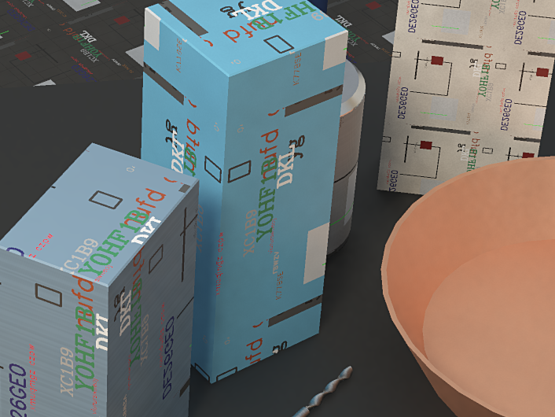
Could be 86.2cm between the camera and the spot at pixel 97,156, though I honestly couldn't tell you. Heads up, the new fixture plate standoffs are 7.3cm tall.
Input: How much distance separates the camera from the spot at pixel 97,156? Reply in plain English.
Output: Close to 100.2cm.
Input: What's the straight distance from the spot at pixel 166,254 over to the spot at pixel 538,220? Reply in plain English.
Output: Around 32.1cm.
